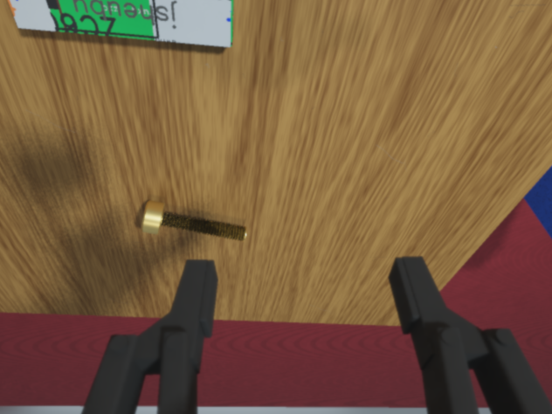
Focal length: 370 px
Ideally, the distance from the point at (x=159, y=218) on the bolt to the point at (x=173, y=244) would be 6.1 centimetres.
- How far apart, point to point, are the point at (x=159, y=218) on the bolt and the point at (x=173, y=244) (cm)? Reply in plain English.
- About 7.6 centimetres, straight-line.
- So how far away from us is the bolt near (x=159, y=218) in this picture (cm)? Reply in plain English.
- Close to 33.2 centimetres.
